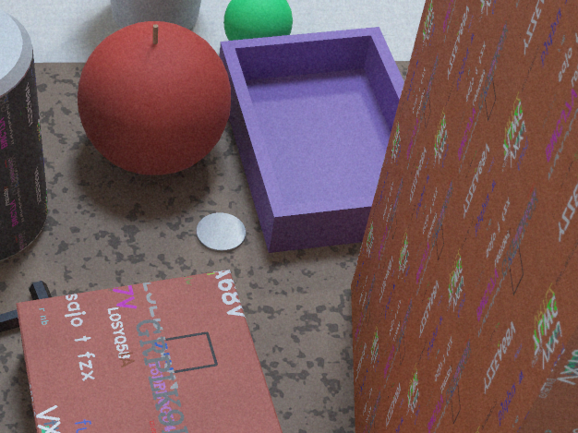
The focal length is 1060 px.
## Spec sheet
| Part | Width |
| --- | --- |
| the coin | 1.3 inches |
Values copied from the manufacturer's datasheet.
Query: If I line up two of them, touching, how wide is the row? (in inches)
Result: 2.6 inches
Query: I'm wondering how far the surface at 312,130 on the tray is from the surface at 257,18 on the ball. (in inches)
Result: ~3.7 inches
